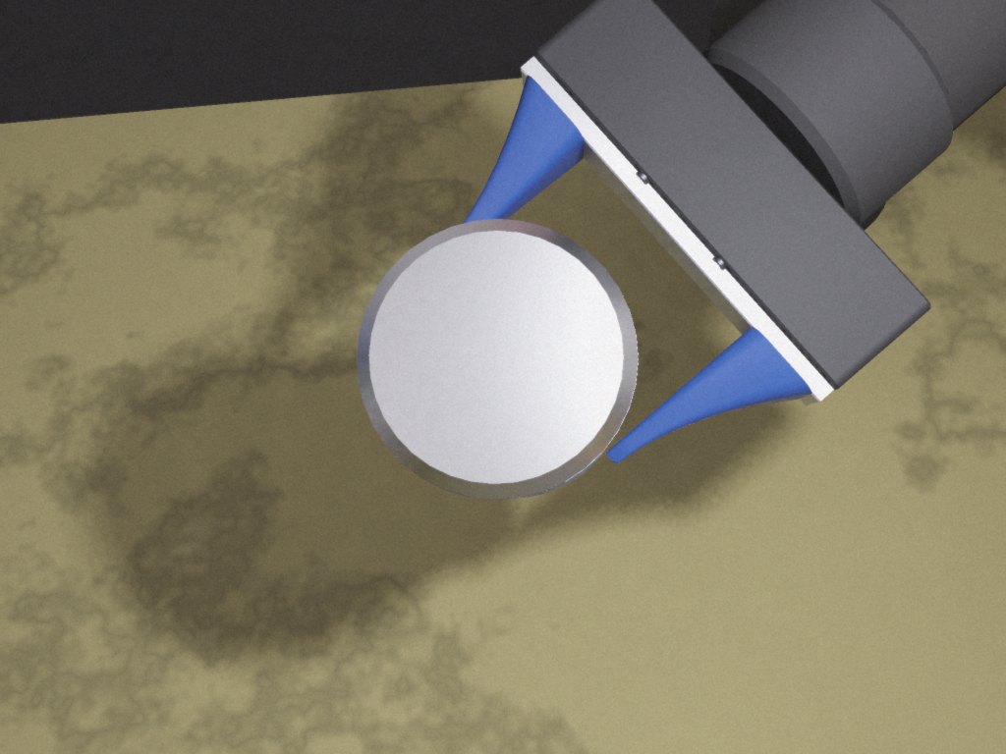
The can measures 73 mm across.
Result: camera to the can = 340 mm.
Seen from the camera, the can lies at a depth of 340 mm.
